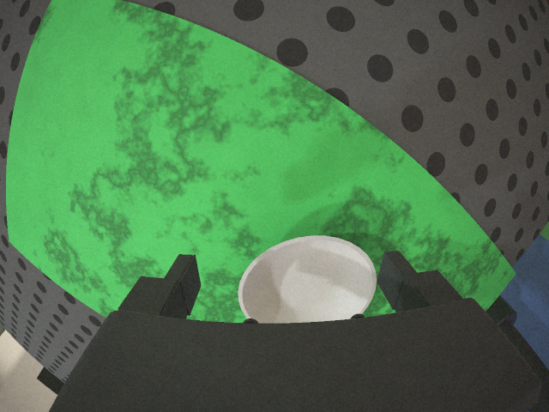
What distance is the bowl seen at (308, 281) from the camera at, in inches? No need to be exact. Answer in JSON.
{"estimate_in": 7}
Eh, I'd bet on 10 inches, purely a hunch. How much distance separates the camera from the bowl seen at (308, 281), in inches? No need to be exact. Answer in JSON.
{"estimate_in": 7}
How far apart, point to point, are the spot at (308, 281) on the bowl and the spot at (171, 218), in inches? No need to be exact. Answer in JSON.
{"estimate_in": 5}
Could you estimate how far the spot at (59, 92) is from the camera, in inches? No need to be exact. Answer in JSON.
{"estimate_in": 5}
